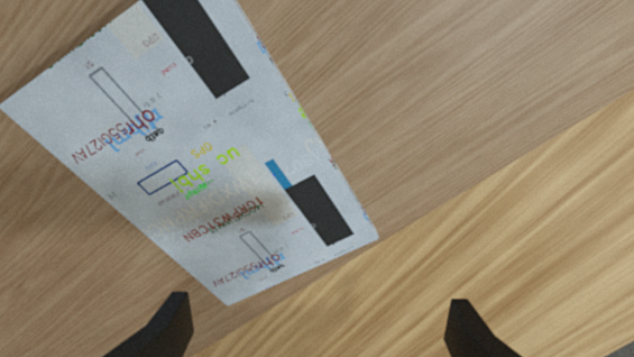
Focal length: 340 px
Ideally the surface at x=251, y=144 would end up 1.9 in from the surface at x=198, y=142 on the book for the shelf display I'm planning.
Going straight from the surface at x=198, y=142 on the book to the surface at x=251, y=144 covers 1.1 in.
